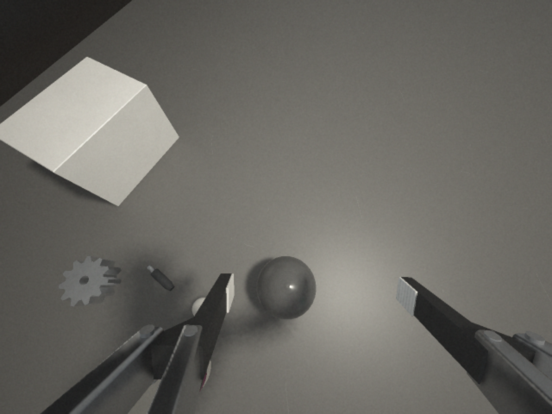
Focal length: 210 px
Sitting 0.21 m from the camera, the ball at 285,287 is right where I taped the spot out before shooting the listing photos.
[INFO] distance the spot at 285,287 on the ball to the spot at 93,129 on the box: 0.269 m
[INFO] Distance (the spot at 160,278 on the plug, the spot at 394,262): 0.303 m
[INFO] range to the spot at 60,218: 0.3 m
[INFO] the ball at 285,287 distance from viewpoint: 0.21 m
